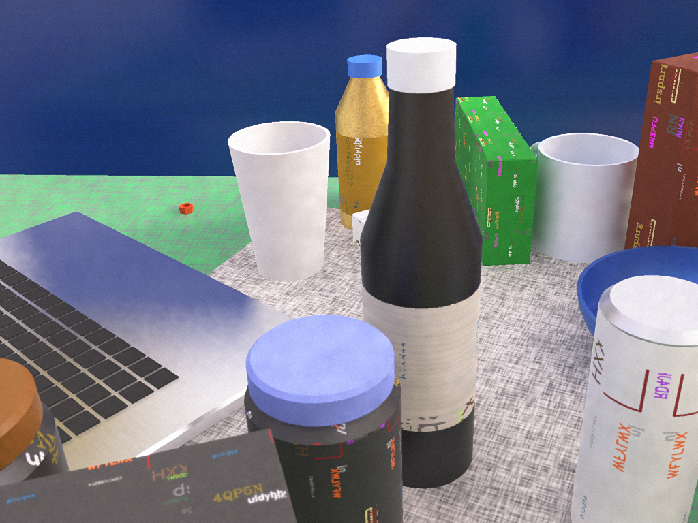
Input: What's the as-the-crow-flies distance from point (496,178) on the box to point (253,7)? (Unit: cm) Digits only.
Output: 46.8
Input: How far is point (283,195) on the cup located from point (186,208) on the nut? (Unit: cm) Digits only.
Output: 20.7
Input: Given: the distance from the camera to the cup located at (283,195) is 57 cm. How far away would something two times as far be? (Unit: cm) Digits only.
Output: 114
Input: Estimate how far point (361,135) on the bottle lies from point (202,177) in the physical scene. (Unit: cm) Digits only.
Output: 25.8
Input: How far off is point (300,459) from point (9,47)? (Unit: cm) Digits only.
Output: 88.5
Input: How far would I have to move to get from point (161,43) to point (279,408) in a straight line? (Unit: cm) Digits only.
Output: 77.3
